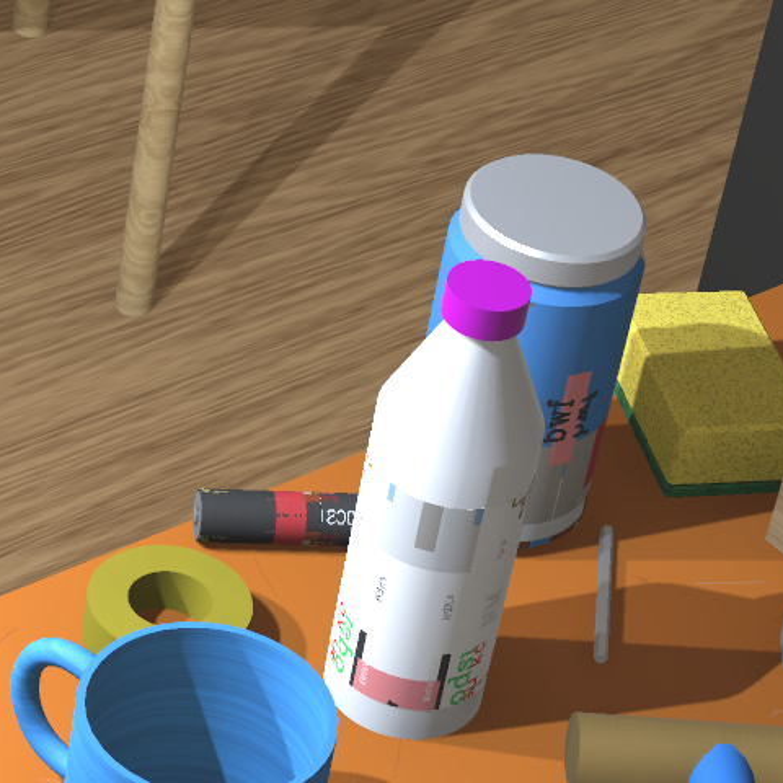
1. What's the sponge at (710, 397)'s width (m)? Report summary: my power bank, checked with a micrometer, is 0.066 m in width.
0.07 m.
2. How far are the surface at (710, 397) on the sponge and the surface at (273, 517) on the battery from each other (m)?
0.2 m.
